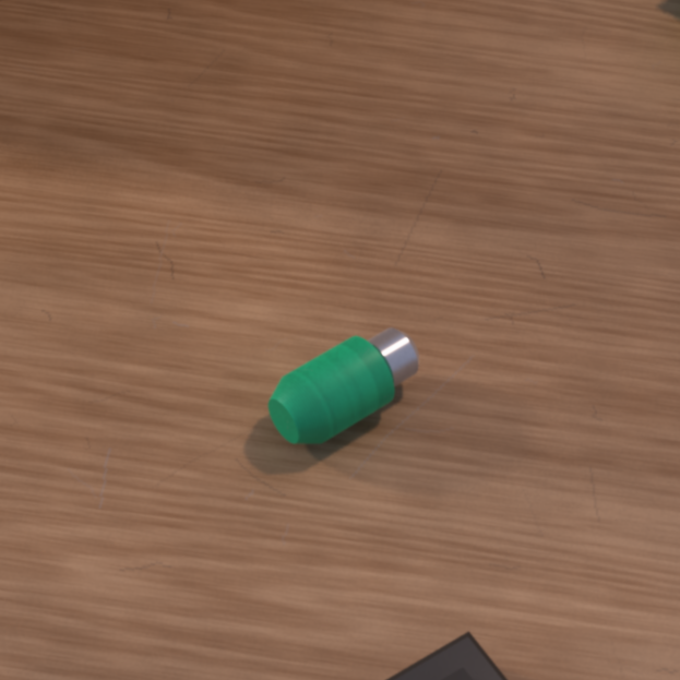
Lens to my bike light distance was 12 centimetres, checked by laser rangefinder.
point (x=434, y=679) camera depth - 41.9 centimetres.
